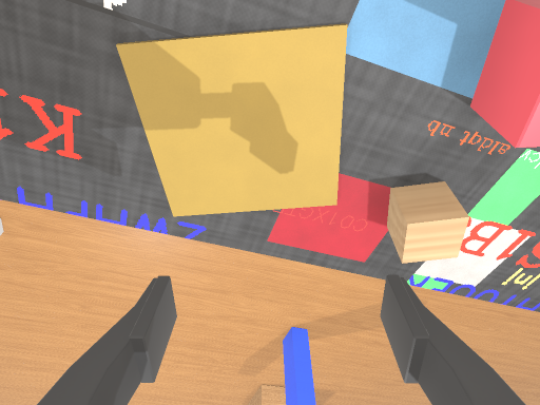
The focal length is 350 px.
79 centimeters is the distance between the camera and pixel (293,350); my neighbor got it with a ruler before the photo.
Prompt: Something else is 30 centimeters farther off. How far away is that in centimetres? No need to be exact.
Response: 109 centimeters.

